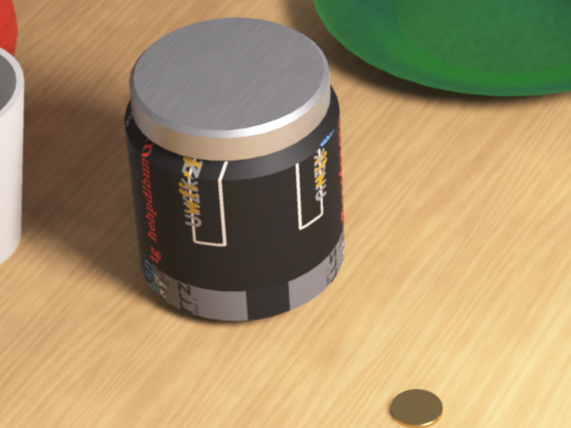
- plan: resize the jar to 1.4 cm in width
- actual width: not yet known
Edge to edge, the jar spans 8.3 cm.
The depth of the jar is 86.8 cm.
